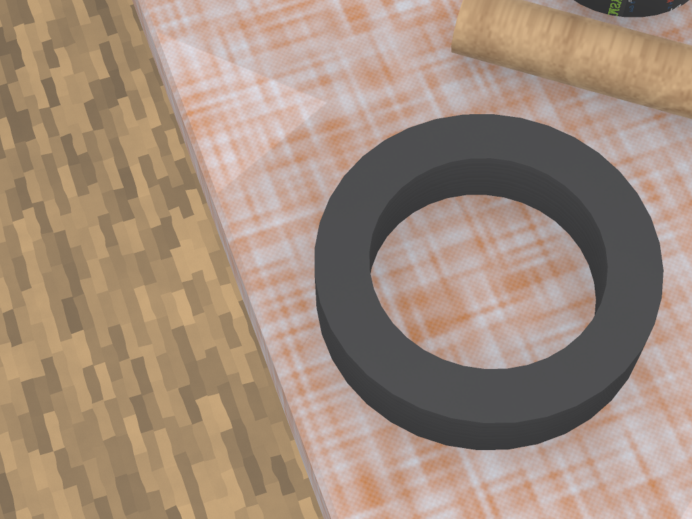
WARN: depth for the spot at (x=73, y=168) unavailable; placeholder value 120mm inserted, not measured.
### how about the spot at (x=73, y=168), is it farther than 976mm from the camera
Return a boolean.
true

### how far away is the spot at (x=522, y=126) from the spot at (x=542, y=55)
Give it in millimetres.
34

